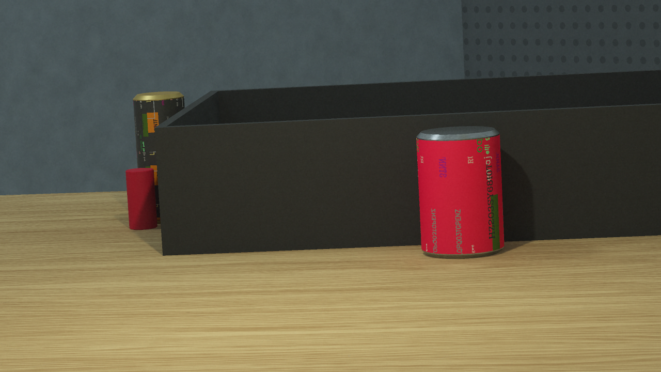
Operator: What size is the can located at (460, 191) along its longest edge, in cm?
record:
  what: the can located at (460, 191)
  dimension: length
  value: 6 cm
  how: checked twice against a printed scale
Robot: 6 cm
